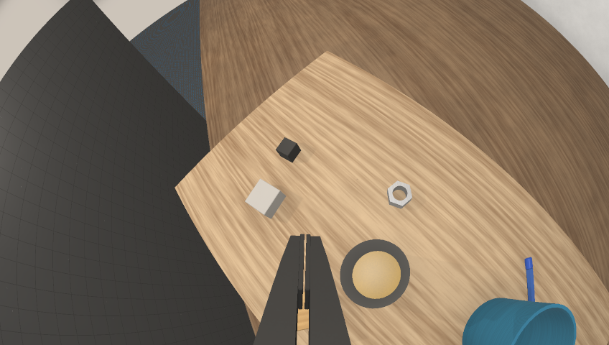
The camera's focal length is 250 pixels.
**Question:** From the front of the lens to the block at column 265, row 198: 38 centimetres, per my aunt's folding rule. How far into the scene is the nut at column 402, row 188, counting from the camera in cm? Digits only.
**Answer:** 35.2

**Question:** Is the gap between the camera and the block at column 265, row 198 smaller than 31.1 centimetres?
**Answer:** Nope.

